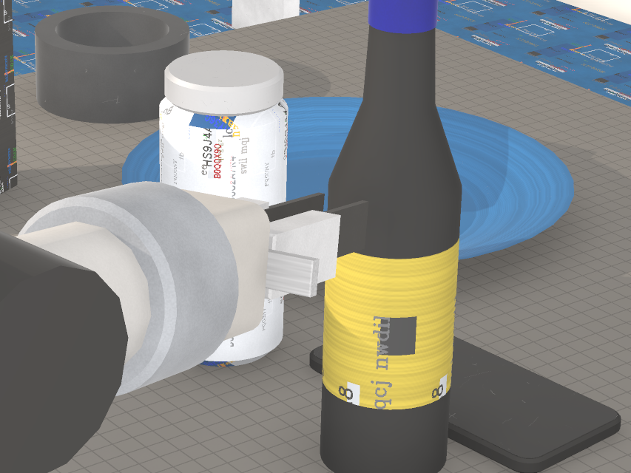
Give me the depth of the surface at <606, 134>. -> 142 centimetres.
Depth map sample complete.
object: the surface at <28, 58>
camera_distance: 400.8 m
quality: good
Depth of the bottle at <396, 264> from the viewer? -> 95 centimetres.
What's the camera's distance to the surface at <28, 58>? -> Roughly 400.8 centimetres. The 400.8 m figure must have the wrong number or unit.
